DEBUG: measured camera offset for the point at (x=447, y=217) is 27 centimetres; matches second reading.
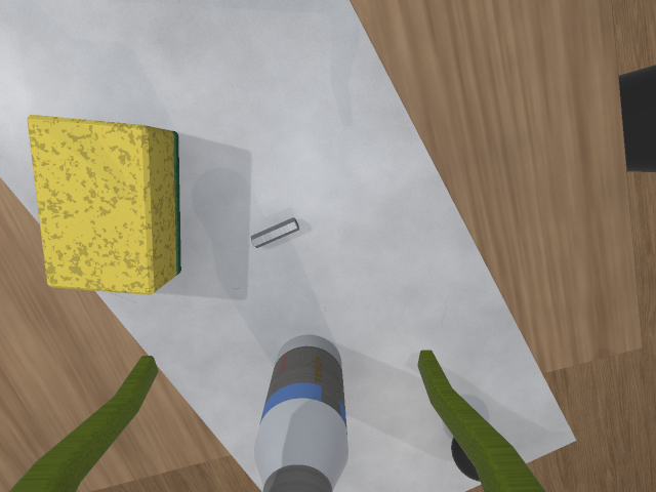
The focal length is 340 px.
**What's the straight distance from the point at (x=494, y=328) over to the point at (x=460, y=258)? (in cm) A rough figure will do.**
7

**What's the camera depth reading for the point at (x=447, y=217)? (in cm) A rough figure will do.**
27

